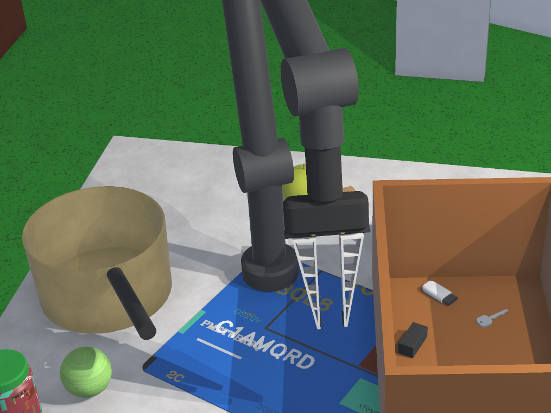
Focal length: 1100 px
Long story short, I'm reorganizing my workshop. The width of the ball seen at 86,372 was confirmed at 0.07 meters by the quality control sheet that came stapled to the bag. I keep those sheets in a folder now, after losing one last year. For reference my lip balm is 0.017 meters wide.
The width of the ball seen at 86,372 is 0.07 meters.
